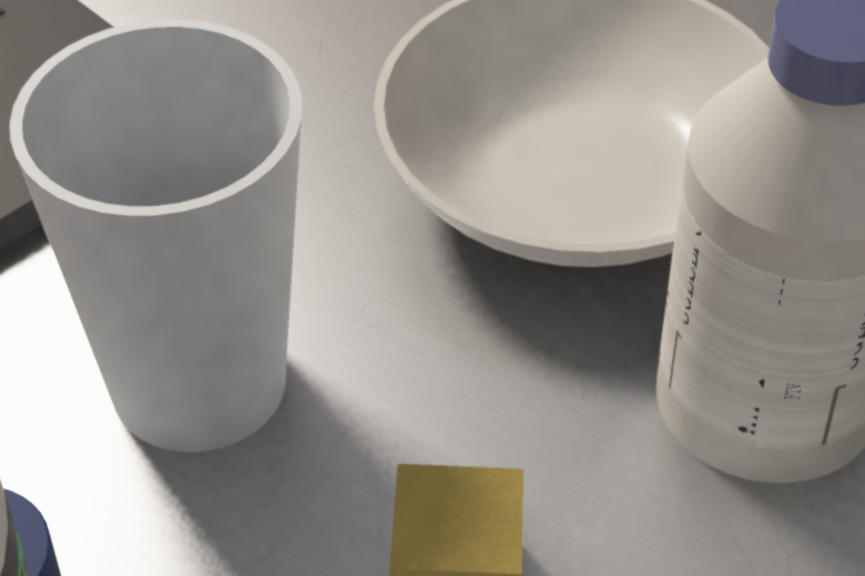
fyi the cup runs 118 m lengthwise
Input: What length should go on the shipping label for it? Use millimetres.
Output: About 118 millimeters, going by the photo. Is 118 m a typo?
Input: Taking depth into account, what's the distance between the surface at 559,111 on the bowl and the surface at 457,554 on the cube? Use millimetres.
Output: 200 millimeters
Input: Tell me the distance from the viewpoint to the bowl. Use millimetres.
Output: 605 millimeters
